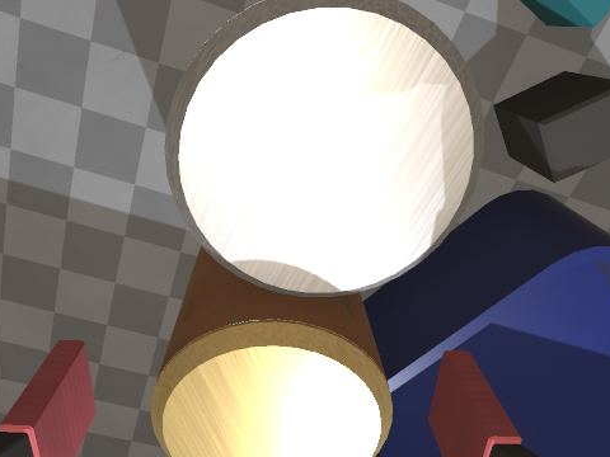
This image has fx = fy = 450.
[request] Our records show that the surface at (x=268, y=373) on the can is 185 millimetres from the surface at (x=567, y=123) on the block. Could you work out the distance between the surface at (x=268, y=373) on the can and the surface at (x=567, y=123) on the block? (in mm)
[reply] 185 millimetres
